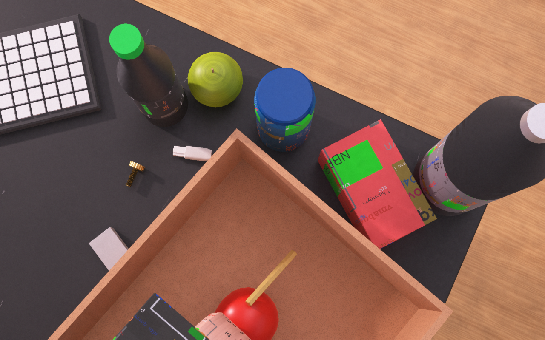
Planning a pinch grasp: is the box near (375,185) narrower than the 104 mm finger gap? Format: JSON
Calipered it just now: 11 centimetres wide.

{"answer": false}

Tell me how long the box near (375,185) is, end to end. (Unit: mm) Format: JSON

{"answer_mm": 158}

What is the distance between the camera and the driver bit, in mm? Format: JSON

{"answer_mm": 902}

